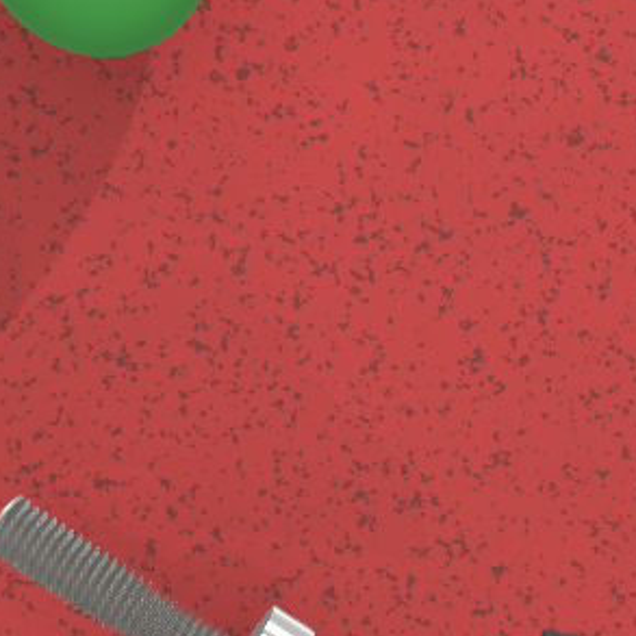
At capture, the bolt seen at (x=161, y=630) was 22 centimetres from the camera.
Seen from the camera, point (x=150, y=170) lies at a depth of 25.6 centimetres.
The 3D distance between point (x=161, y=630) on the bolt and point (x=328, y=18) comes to 16.4 centimetres.
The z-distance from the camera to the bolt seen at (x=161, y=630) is 22 centimetres.
